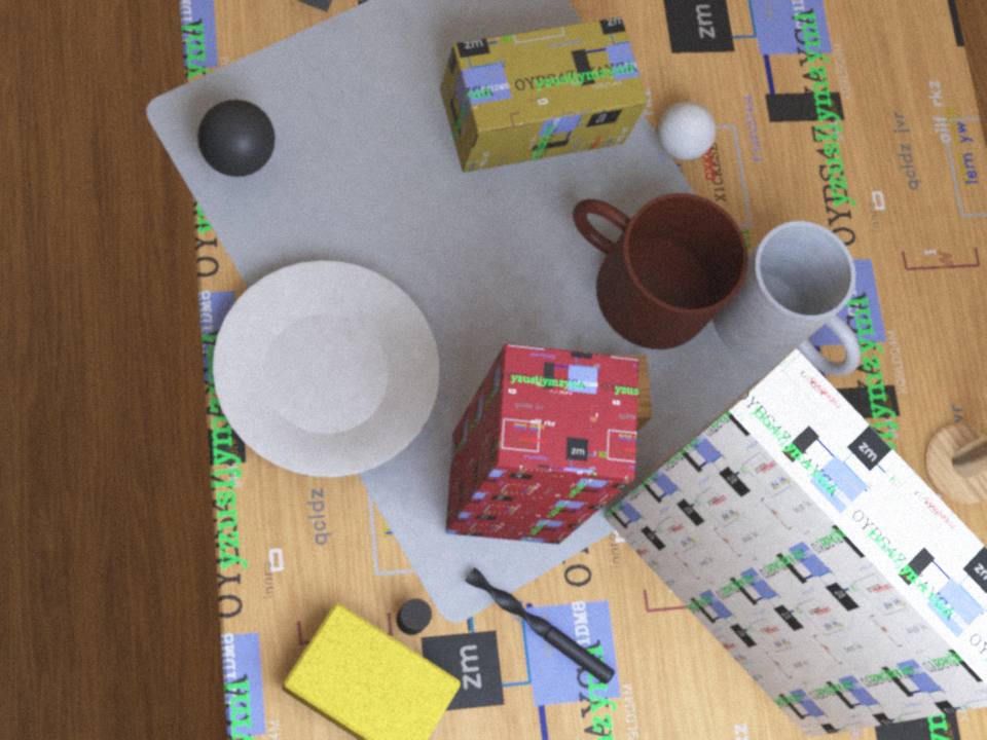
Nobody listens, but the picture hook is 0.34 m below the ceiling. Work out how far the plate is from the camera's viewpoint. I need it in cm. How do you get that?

Physical size ~ 14.8 cm
Edges: (213, 368), (438, 368)
Size in pixels = 438 - 213 = 225 px
Focal length ~ 1580 px
Depth = focal length * physical size / size in pixels = 1580 * 14.8 / 225 = 103.9 cm
